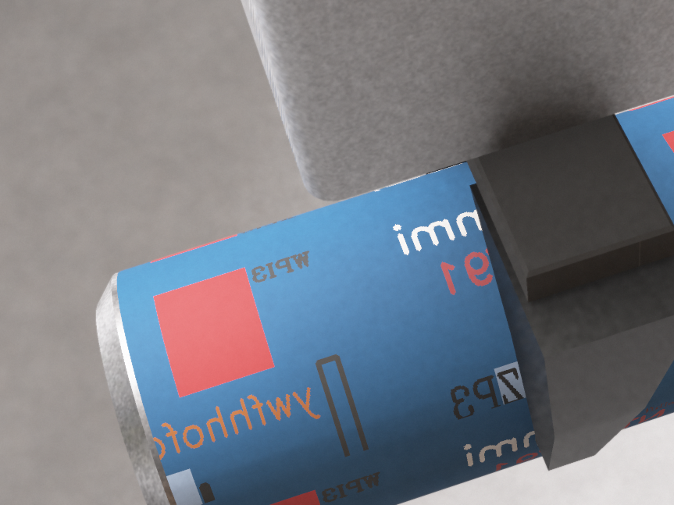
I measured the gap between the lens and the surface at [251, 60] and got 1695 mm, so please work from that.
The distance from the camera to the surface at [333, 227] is 237 mm.
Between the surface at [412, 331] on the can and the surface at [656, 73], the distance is 75 mm.
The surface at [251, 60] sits 1695 mm from the camera.
